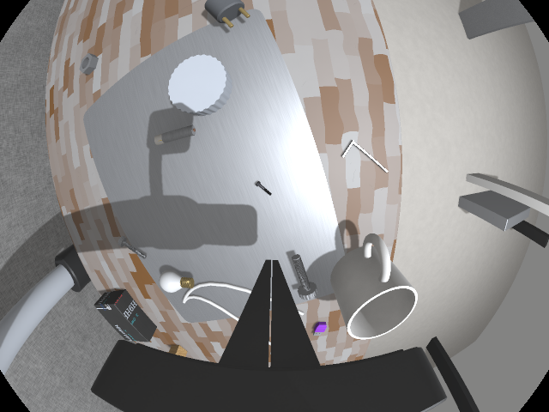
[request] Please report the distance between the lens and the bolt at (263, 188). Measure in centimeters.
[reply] 19.2 centimeters.
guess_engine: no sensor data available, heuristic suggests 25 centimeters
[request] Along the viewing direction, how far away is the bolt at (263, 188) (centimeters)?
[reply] 19.2 centimeters.
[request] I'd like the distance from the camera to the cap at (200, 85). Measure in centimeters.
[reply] 14 centimeters.
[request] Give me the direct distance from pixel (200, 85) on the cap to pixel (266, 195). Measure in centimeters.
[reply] 12.2 centimeters.
